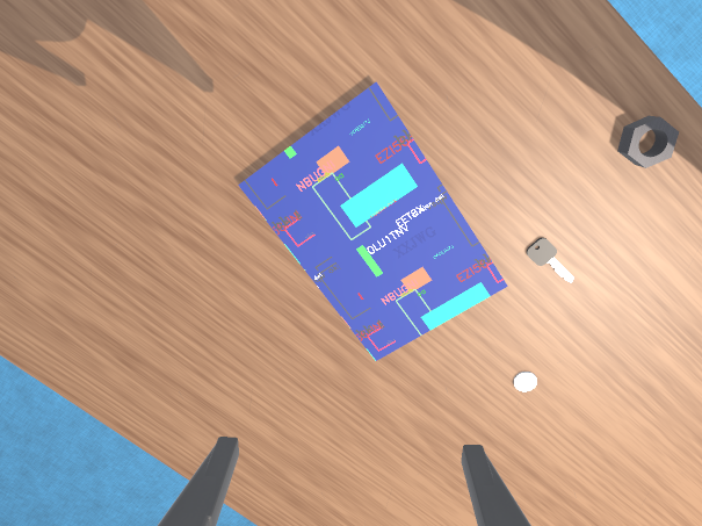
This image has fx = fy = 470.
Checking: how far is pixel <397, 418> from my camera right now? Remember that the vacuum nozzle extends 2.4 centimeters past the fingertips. That's 46.9 centimeters.
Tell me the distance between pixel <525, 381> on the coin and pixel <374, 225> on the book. That's roughly 21 centimeters.
